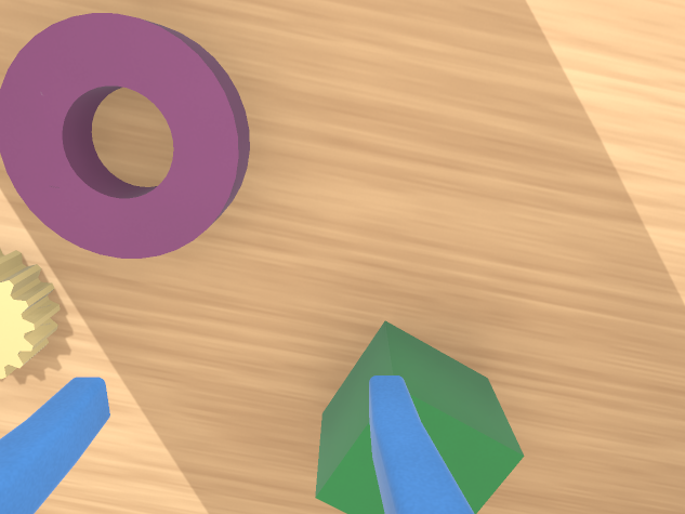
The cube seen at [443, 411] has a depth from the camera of 156 mm.
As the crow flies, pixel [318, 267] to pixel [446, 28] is 86 mm.
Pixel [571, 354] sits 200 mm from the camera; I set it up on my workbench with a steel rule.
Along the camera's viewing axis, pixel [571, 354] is 200 mm out.
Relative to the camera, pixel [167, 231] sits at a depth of 168 mm.
